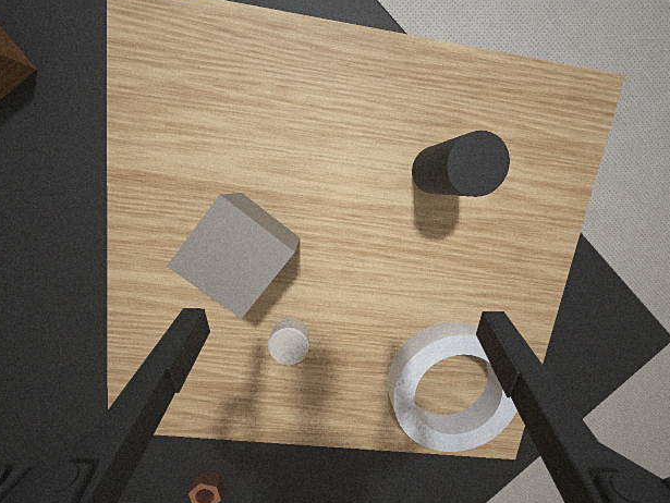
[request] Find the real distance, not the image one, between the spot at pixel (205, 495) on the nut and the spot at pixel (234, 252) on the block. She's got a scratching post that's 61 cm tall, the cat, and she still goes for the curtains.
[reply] approx. 25.4 cm
